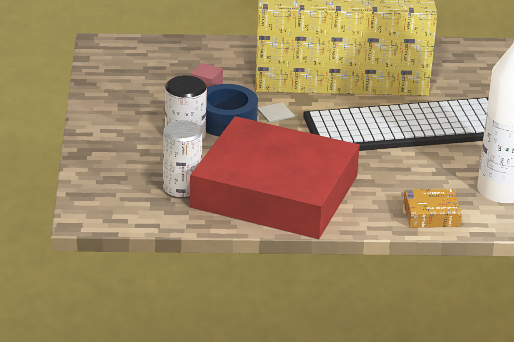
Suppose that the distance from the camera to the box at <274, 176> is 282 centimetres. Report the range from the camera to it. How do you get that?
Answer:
Distance from the camera ≈ 282.0 cm (from the question)
Answer: 282.0 cm
